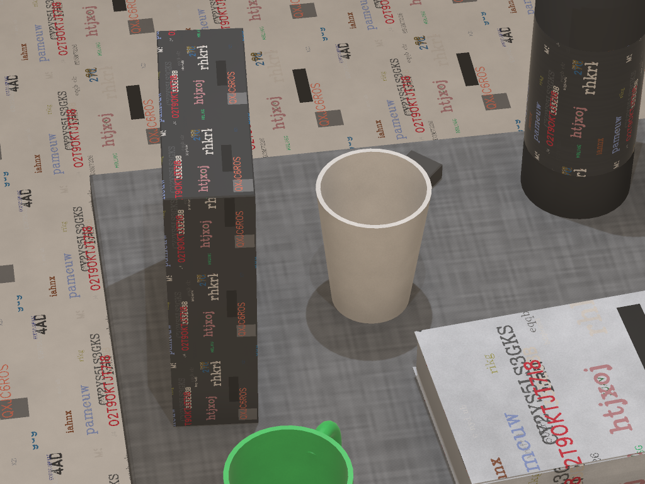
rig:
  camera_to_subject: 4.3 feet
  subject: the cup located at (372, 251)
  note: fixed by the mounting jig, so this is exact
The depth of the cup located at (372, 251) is 4.3 feet.
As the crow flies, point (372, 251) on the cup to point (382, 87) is 3.1 feet.
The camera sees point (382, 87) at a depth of 7.4 feet.
